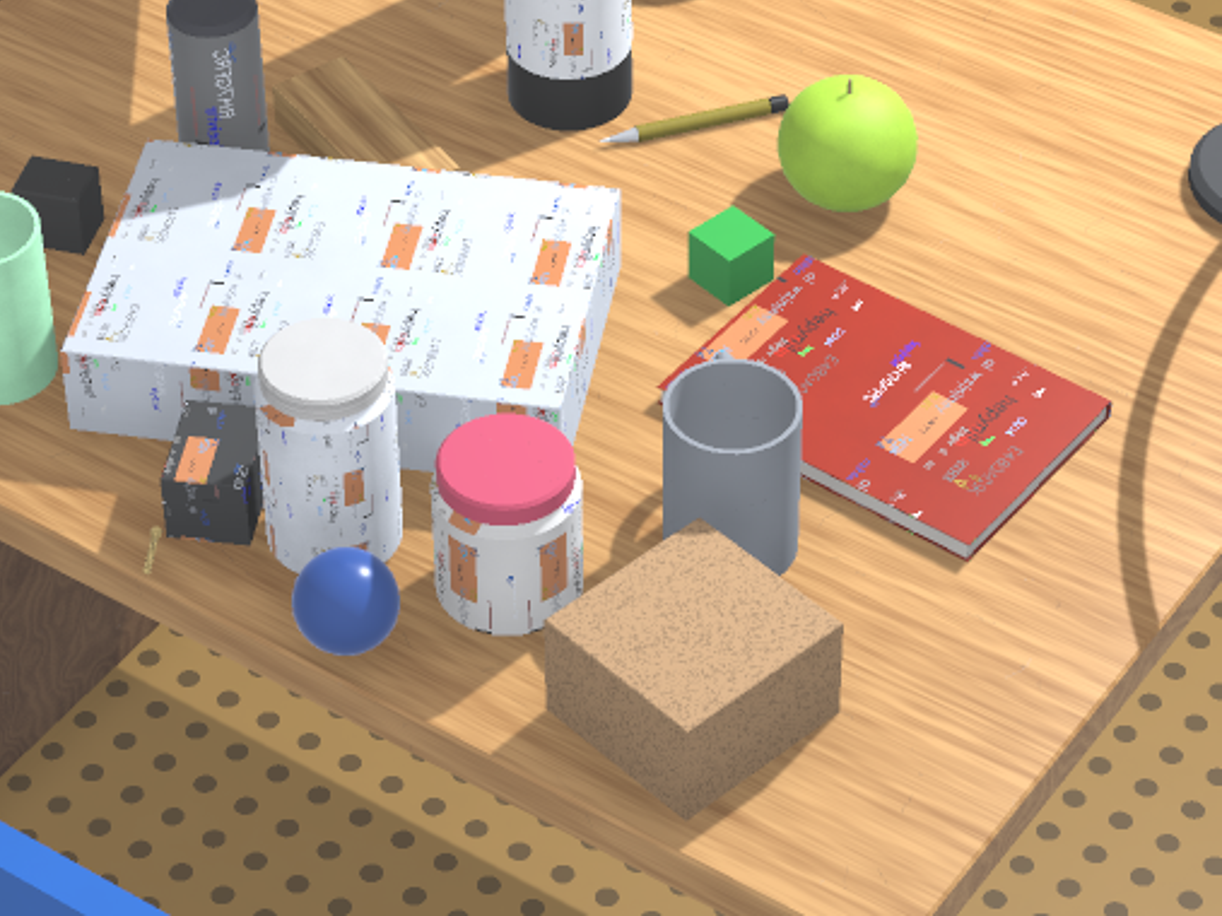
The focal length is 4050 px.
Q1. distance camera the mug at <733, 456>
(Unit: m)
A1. 2.09 m

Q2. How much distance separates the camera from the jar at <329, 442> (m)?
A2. 2.09 m

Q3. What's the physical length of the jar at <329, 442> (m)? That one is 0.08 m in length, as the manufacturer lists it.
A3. 0.08 m

